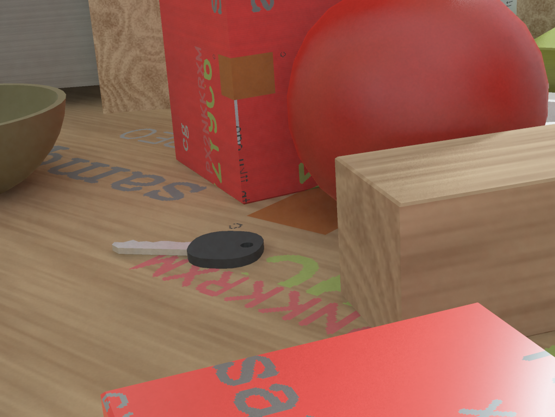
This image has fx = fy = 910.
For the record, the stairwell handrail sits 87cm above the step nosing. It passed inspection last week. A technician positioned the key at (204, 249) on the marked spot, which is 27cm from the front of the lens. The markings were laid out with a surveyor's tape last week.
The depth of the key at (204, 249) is 27cm.
